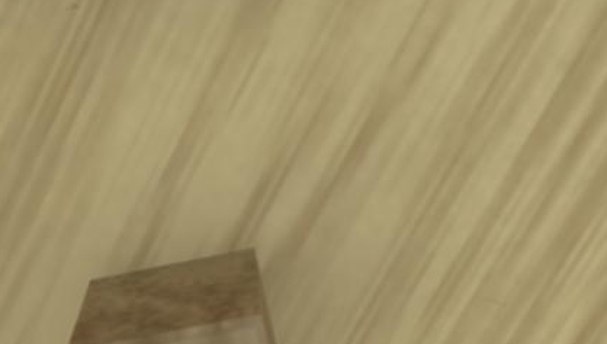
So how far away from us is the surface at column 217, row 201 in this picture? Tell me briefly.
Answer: Its depth is about 6.1 inches.
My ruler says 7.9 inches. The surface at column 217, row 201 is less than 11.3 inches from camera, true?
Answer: yes
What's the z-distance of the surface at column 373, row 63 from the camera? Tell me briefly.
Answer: 7.7 inches.
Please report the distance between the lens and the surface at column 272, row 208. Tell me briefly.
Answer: 8 inches from the camera.
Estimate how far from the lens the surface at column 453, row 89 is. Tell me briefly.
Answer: The camera is 7.8 inches from the surface at column 453, row 89.
